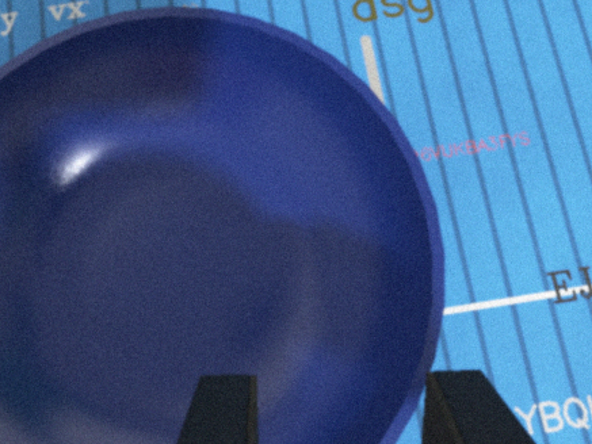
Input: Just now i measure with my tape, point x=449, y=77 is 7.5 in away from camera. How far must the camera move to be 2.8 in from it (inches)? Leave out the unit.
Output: 4.7
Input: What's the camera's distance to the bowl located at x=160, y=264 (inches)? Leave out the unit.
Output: 7
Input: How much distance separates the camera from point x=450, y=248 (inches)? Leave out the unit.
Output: 7.1
